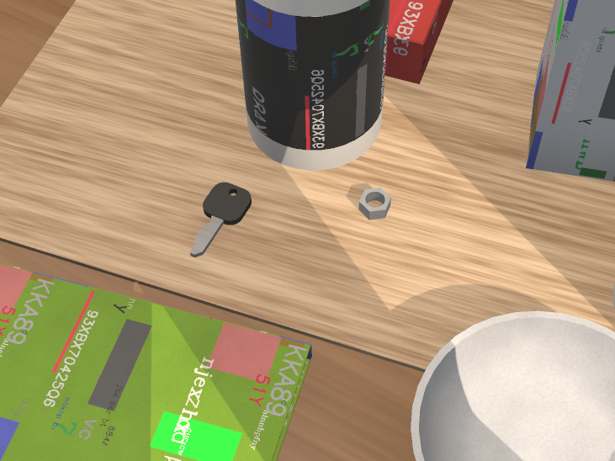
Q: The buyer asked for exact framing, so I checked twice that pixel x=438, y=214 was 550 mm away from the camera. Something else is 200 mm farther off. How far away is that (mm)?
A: 750 mm.
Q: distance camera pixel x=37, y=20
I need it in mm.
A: 646 mm.
